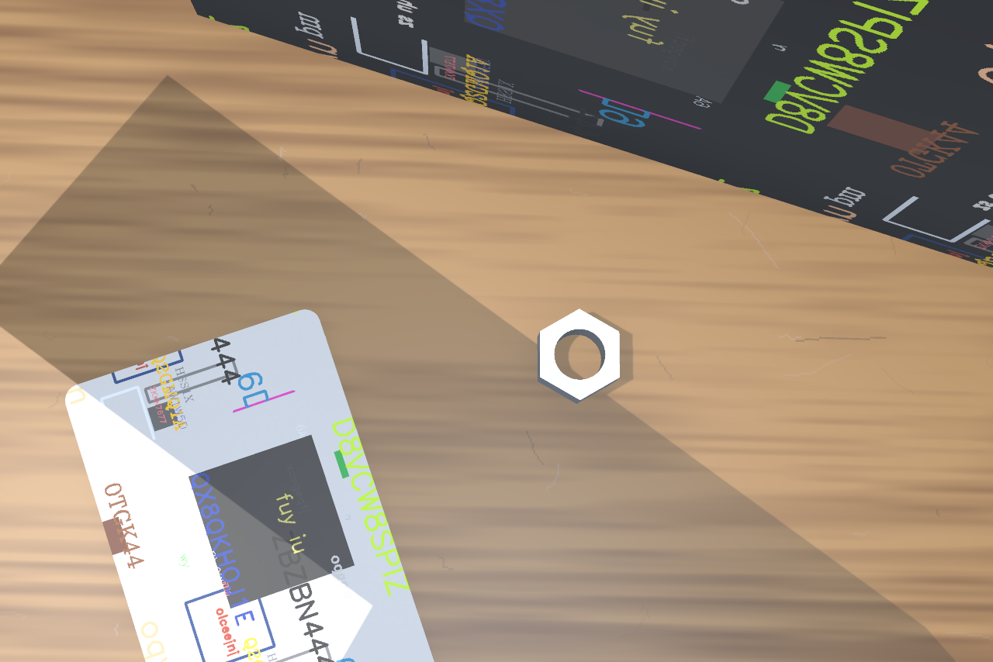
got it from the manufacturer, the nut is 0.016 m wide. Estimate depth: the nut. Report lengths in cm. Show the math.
Physical size = 1.6 cm (your figure)
Edges: (538, 356), (619, 356)
Size in pixels = 619 − 538 = 81 px
Focal length ≈ 1520 px
Distance = focal length × physical size ÷ size in pixels = 1520 × 1.6 ÷ 81 = 30.0 cm
